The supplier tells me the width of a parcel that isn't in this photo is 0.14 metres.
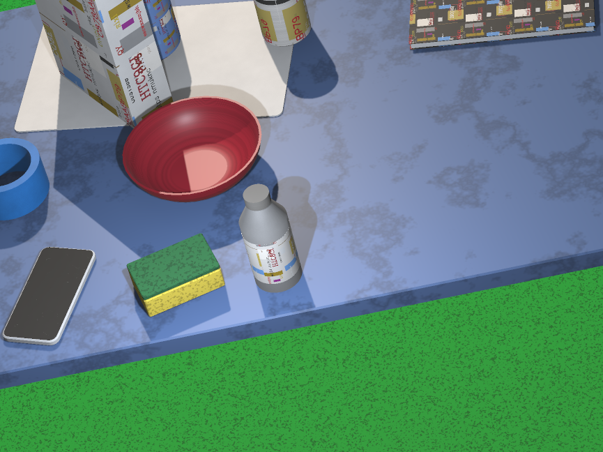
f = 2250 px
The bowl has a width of 0.17 metres.
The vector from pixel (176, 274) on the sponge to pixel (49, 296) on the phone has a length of 0.16 metres.
